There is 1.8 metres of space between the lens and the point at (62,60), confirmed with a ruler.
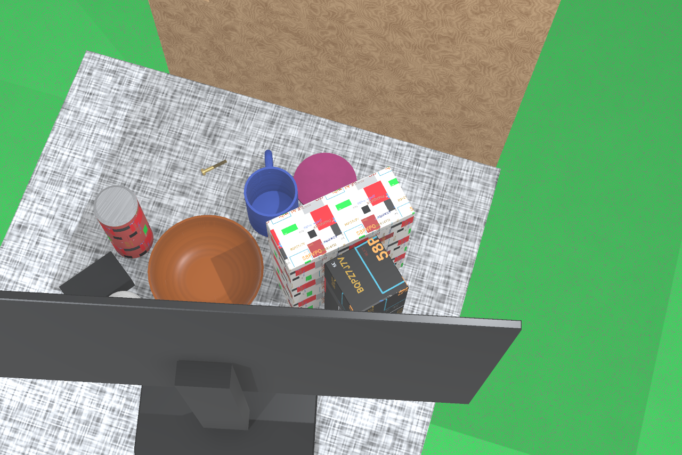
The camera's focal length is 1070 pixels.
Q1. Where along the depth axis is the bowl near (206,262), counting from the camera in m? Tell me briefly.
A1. The camera is separated from the bowl near (206,262) by 1.099 metres.

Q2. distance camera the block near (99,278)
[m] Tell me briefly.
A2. The camera sees the block near (99,278) at a depth of 1.072 metres.

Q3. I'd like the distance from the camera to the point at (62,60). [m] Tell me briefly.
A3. The point at (62,60) has a depth from the camera of 1.8 metres.

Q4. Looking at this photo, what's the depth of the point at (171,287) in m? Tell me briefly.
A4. The point at (171,287) sits 1.085 metres from the camera.

